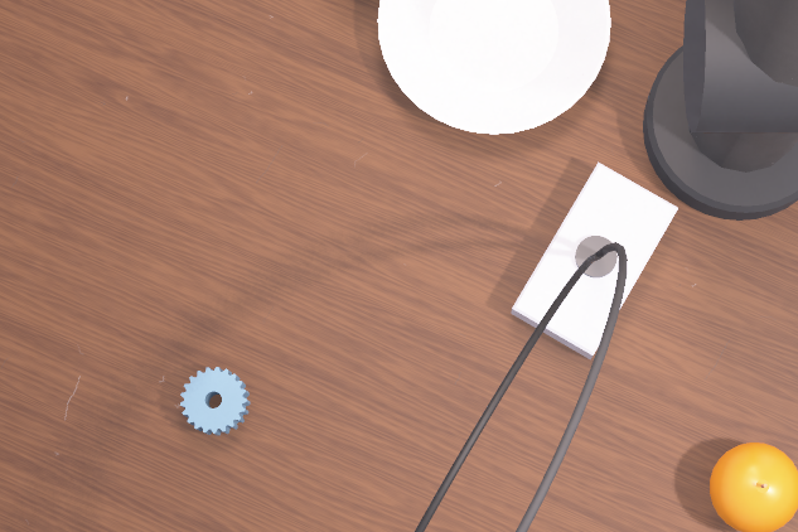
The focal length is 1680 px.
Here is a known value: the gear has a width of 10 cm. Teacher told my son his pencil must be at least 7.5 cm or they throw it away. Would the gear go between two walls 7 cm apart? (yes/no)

No.

